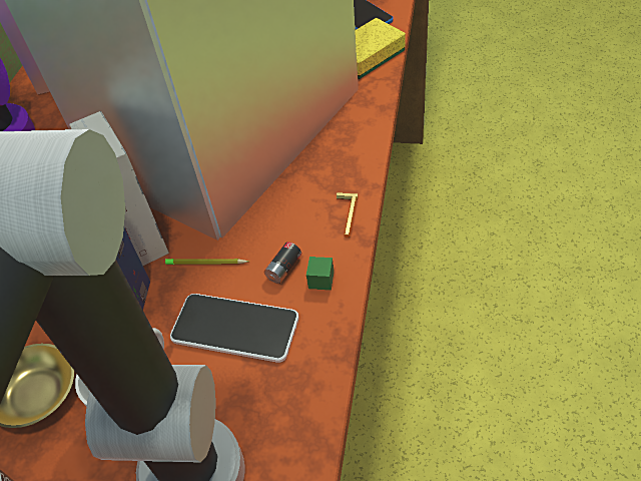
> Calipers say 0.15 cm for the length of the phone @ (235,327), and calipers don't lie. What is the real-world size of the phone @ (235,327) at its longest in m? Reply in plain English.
About 0.146 m, going by the photo. Is 0.15 cm a typo?
